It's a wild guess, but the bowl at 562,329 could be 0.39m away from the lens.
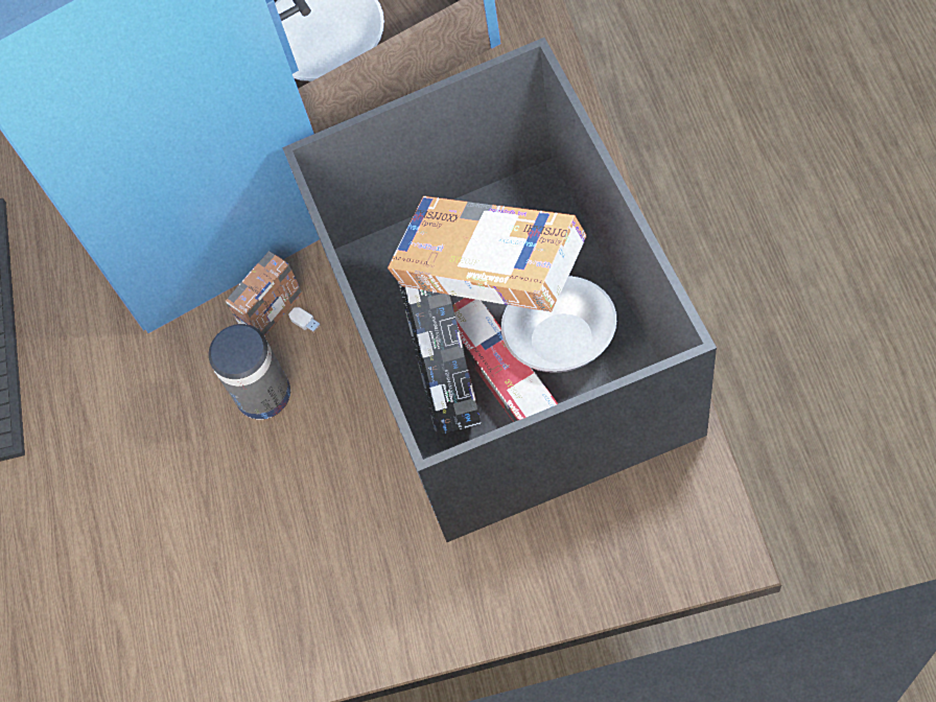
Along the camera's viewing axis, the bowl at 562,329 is 1.58m out.
